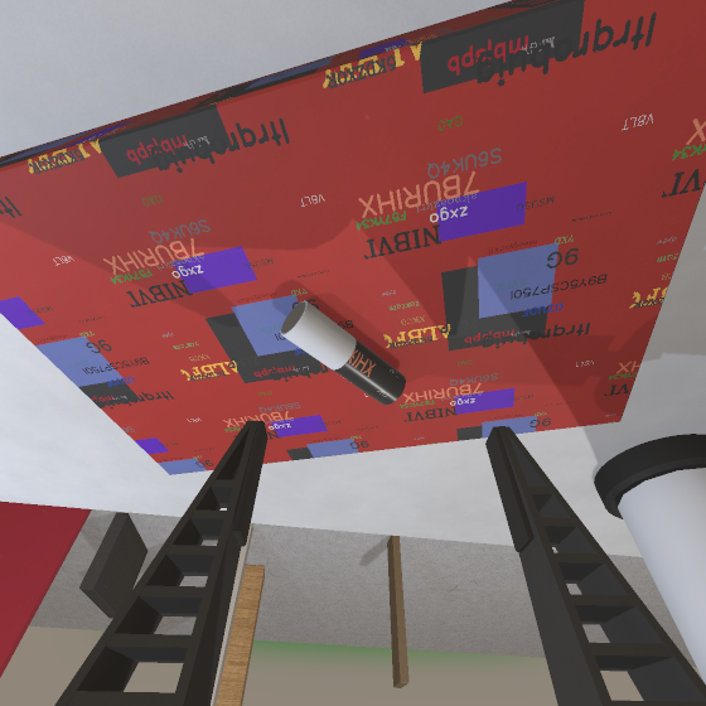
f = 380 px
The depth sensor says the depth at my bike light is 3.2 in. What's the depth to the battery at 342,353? 5.2 in
